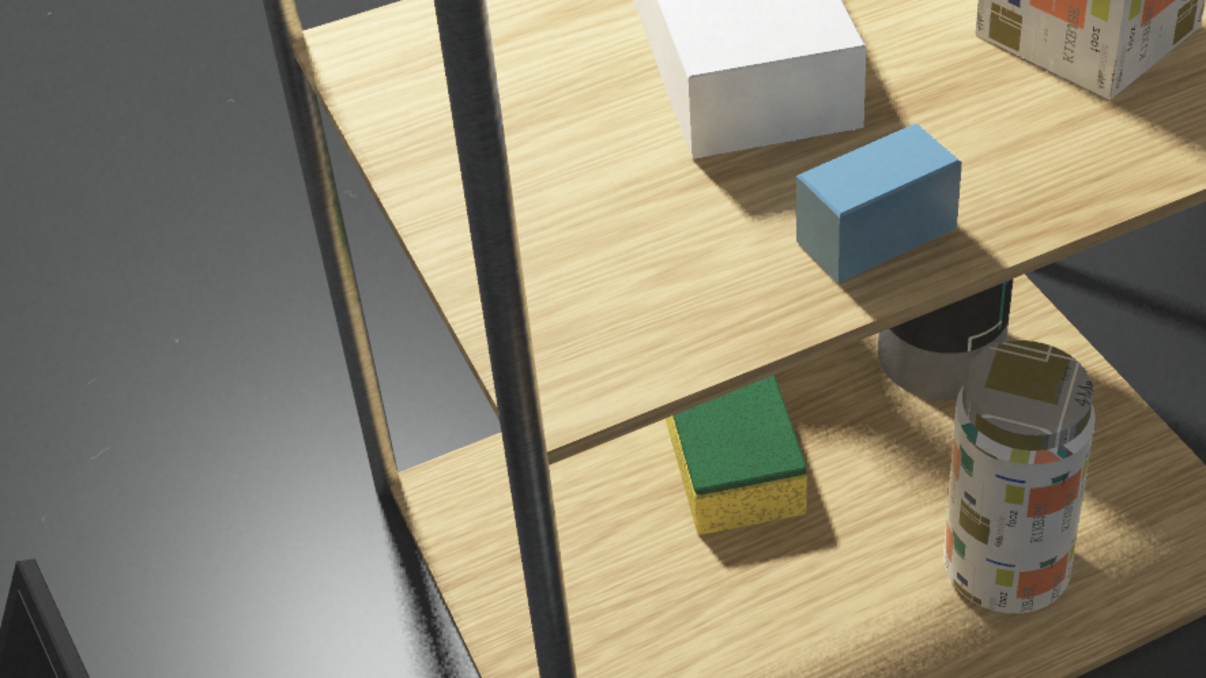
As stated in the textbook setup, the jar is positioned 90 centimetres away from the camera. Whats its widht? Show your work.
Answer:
Depth = 90.0 cm (as stated)
Opposite edges: (951, 467), (1084, 486)
Span in pixels = sqrt((1084 - 951)^2 + (486 - 467)^2) = 134 px
Focal length ≈ 1810 px
Actual span = depth * span in pixels / focal length = 90.0 * 134 / 1810 = 6.7 cm
